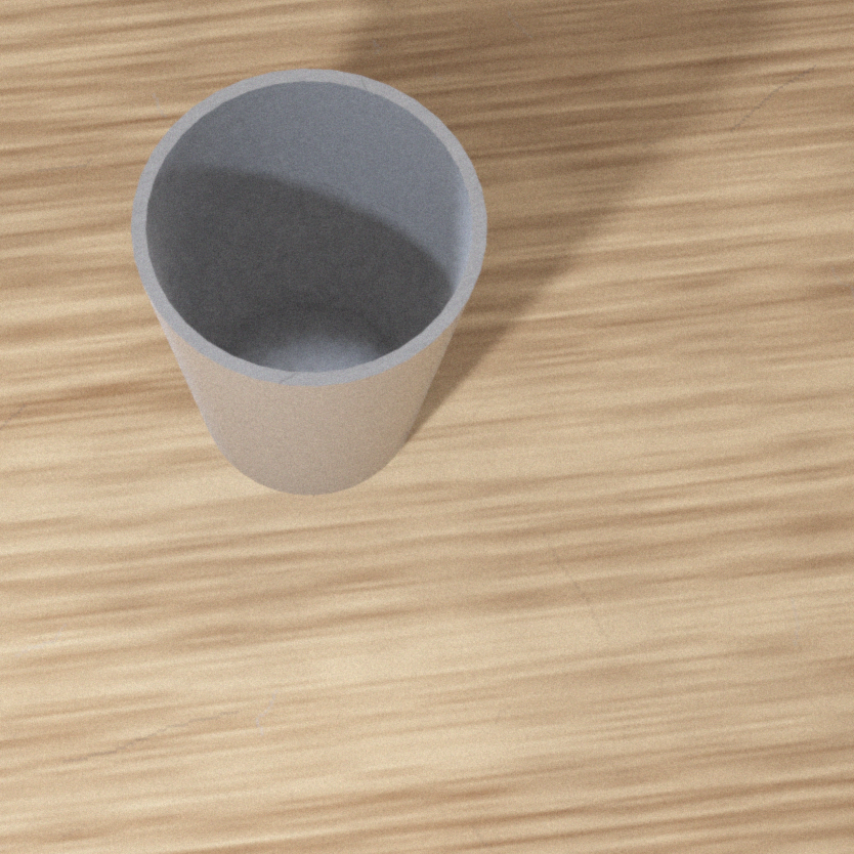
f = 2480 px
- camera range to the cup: 580mm
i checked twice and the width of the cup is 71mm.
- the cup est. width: 71mm
